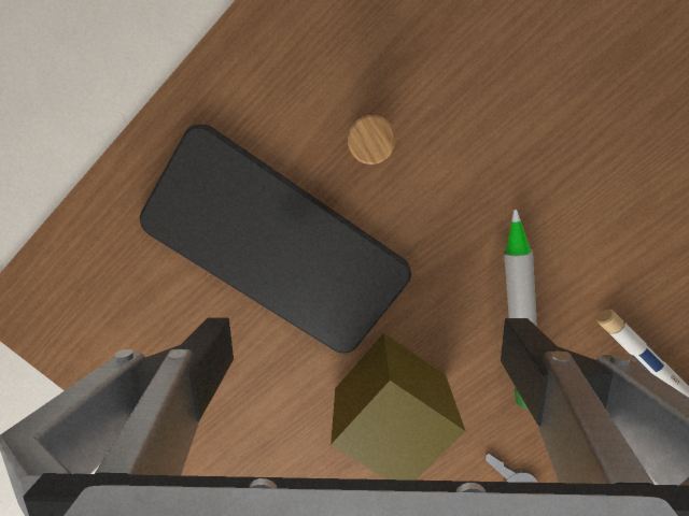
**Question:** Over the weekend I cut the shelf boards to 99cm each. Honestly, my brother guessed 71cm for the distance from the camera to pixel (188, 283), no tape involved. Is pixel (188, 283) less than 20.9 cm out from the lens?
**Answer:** no

